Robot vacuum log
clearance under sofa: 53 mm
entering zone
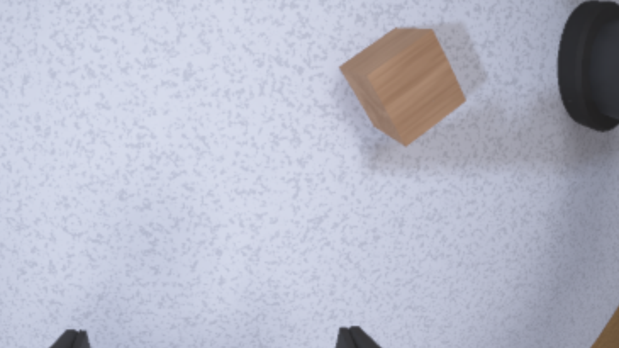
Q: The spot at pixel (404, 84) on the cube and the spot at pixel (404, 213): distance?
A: ~93 mm
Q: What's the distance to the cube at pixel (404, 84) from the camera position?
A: ~172 mm
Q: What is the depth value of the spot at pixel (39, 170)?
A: ~180 mm
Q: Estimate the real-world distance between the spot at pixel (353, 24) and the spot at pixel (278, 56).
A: ~42 mm
